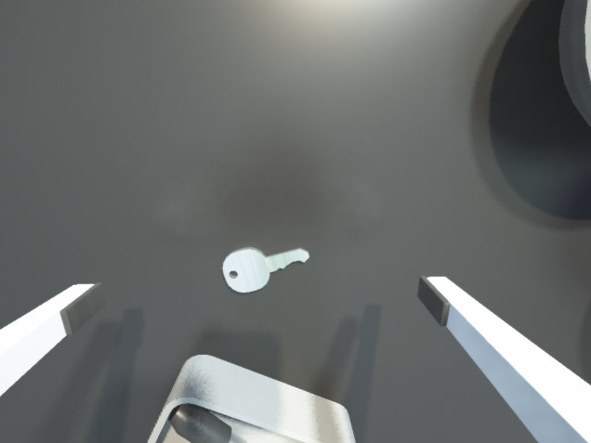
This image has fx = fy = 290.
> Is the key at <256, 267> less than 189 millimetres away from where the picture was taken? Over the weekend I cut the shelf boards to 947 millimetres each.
yes
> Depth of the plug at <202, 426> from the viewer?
~138 millimetres
